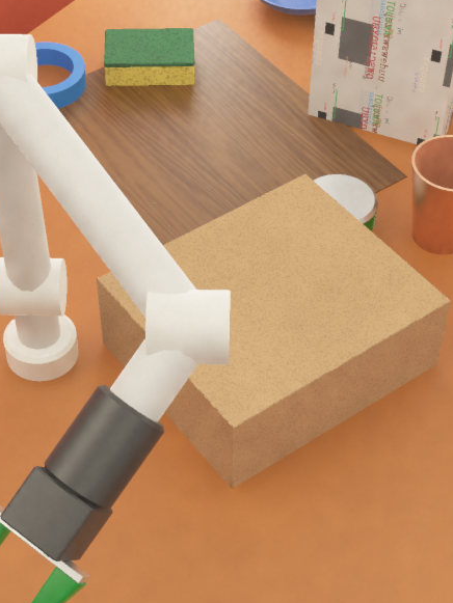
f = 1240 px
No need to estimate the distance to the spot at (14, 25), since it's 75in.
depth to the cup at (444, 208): 51in
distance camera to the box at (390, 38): 55in
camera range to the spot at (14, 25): 75in
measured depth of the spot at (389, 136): 58in
